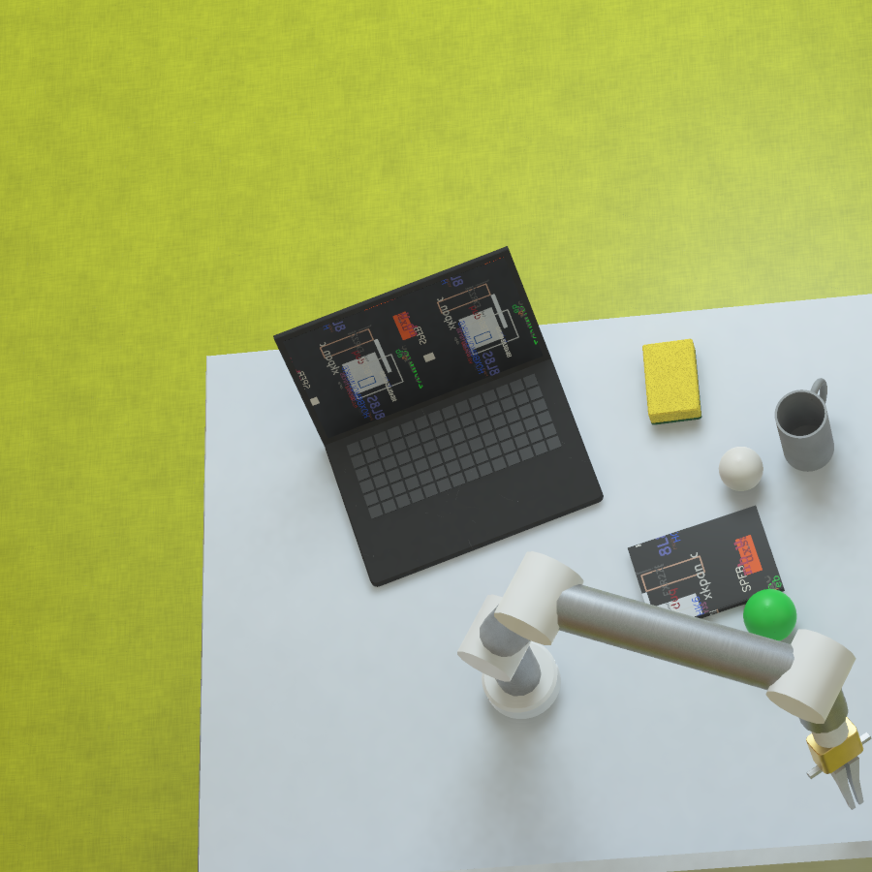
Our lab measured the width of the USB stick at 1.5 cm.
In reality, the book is 12 cm wide.
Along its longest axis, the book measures 17 cm.
